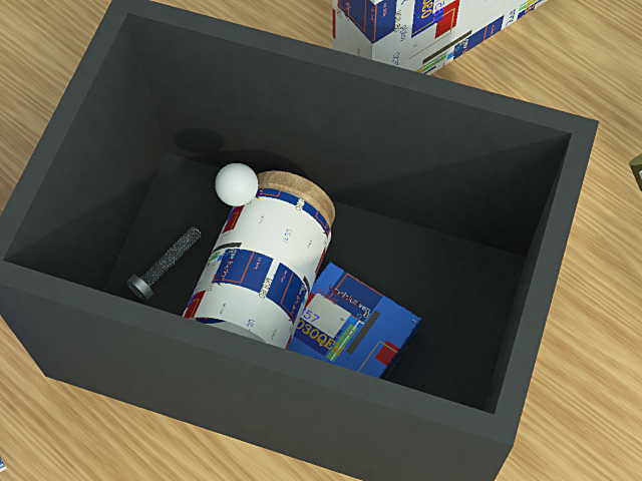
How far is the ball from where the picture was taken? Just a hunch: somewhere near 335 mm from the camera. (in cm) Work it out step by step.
True size ≈ 2.7 cm
Edge pixels: (215, 184), (257, 184)
Size in pixels = 257 − 215 = 42 px
Focal length ≈ 1100 px
Depth = focal length × true size ÷ size in pixels = 1100 × 2.7 ÷ 42 = 70.7 cm
